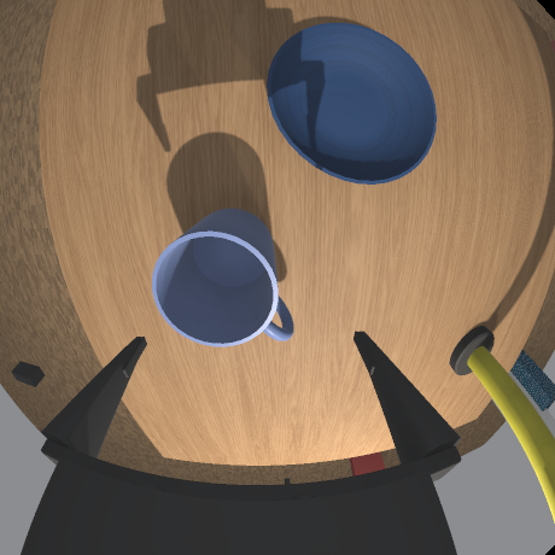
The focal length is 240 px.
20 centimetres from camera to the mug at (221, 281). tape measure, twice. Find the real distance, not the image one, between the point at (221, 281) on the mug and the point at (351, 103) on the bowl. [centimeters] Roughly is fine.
18 centimetres
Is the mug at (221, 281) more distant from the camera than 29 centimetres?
Nope
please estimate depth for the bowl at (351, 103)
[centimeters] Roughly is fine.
15 centimetres
